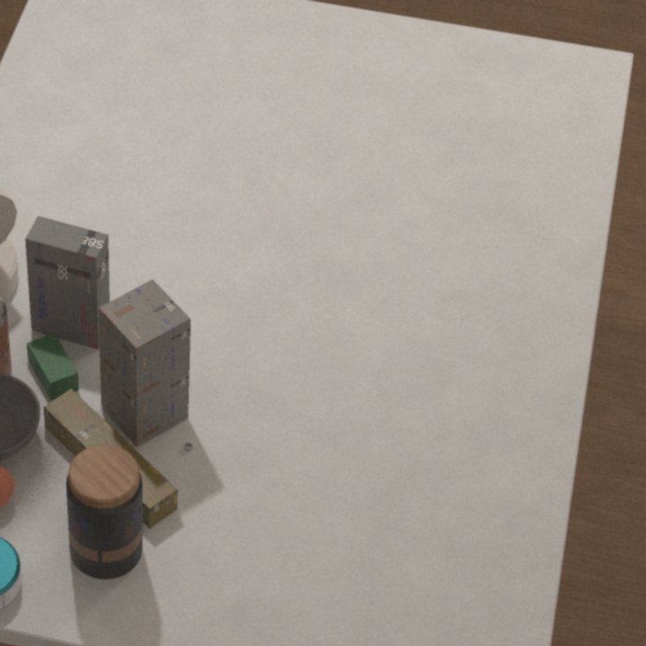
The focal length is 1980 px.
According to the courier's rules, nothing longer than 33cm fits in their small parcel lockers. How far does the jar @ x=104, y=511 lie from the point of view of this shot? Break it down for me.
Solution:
True size ~ 7.8 cm
Edge pixels: (67, 512), (142, 512)
Size in pixels = 142 - 67 = 75 px
Distance = focal length * true size / size in pixels = 1980 * 7.8 / 75 = 205.9 cm
